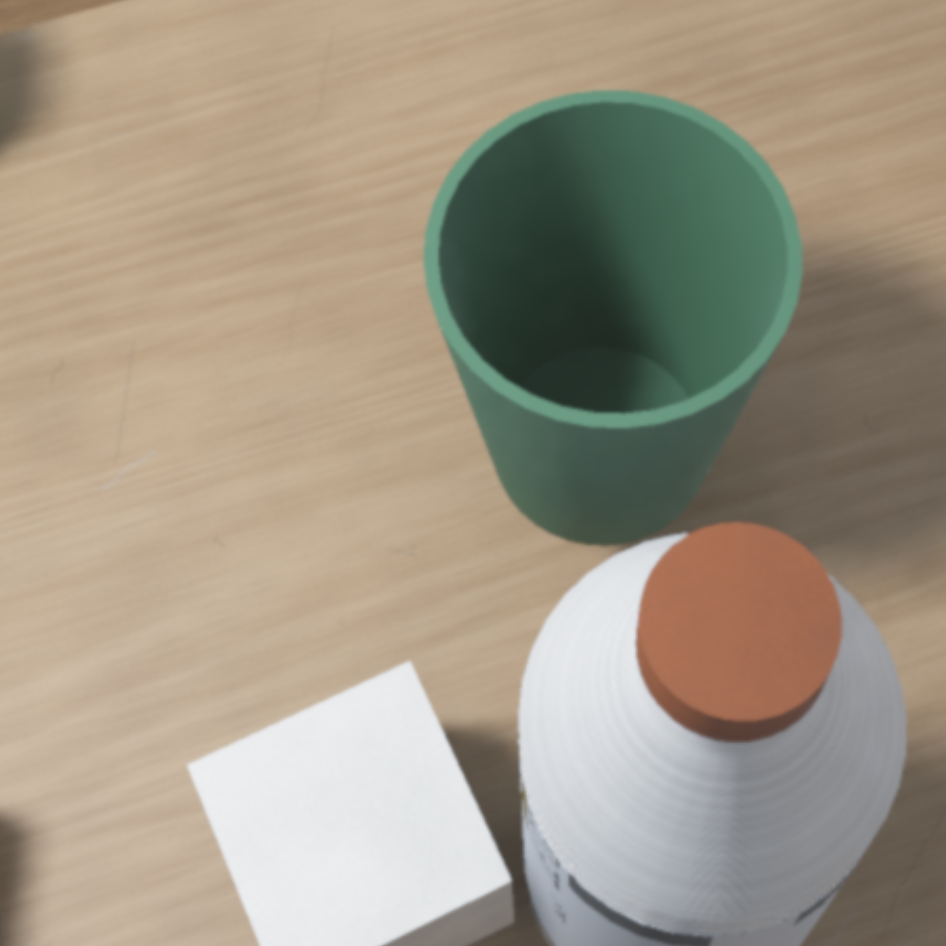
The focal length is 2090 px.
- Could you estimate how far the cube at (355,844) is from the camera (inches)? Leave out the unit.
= 16.7
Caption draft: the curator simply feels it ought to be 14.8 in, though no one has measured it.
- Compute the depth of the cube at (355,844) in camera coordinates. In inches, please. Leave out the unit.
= 16.7
